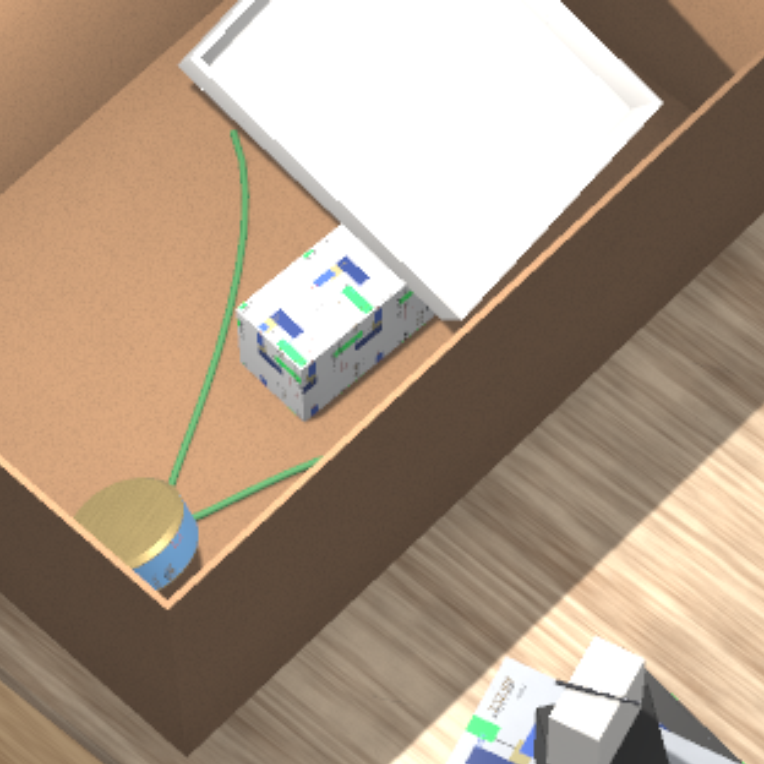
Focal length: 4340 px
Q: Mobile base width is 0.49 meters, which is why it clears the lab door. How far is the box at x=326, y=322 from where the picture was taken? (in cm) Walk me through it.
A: Actual span ≈ 11.5 cm
Edge pixels: (257, 376), (387, 269)
Span in pixels = √((387 − 257)² + (376 − 269)²) = 168 px
Distance from the camera = focal length × actual span / span in pixels = 4340 × 11.5 / 168 = 297.1 cm
